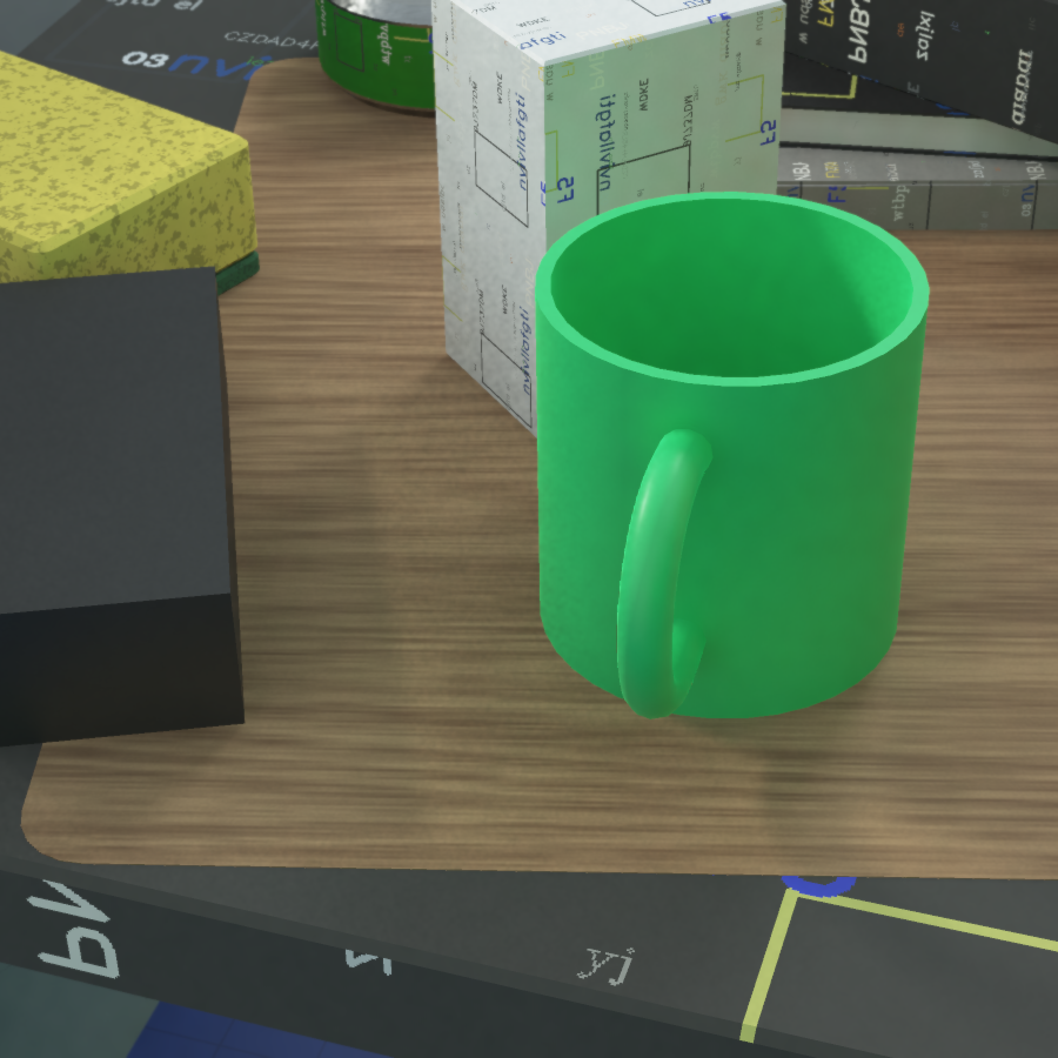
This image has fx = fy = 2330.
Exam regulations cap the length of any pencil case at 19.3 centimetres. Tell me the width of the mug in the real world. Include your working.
Depth ≈ 45.4 cm
Opposite edges: (538, 457), (913, 452)
Size in the image = sqrt((913 - 538)^2 + (457 - 452)^2) = 375 px
True size = depth * size in the image / focal length = 45.4 * 375 / 2330 = 7.3 cm
